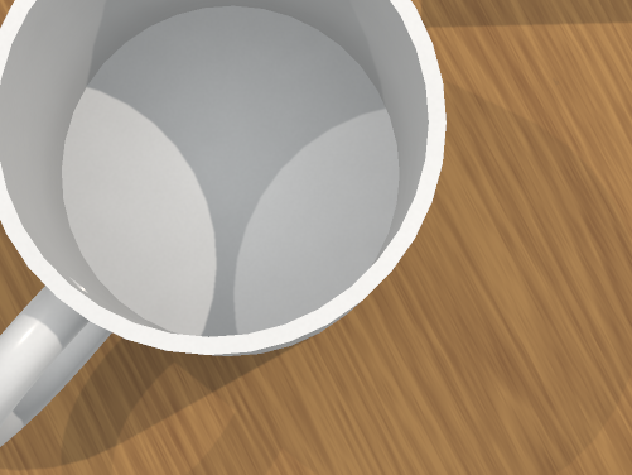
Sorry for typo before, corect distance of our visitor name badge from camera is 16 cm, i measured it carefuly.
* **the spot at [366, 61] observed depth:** 36.3 cm
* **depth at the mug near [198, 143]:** 37.4 cm
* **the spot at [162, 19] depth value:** 37.4 cm
